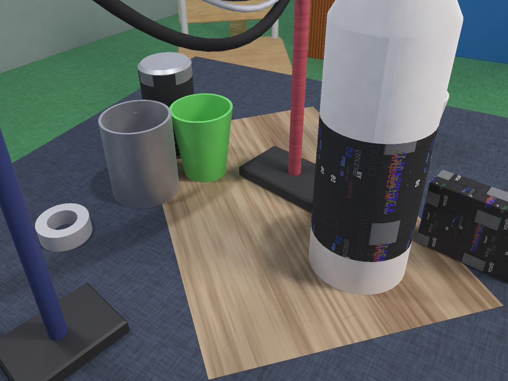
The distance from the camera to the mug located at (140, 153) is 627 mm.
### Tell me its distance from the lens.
627 mm

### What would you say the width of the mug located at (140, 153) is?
93 mm

